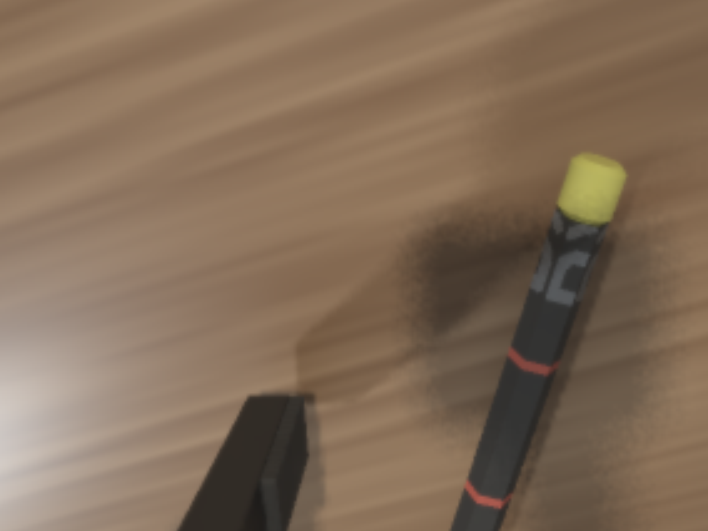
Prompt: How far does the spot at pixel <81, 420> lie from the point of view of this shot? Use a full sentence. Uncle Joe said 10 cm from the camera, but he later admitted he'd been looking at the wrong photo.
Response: Measured from the camera, the spot at pixel <81, 420> is 15 cm away.

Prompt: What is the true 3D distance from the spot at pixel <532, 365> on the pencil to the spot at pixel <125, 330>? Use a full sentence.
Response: Taking depth into account, the spot at pixel <532, 365> on the pencil and the spot at pixel <125, 330> are 7 cm apart.

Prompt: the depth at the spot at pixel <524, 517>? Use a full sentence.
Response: The range from the camera to the spot at pixel <524, 517> is 15 cm.

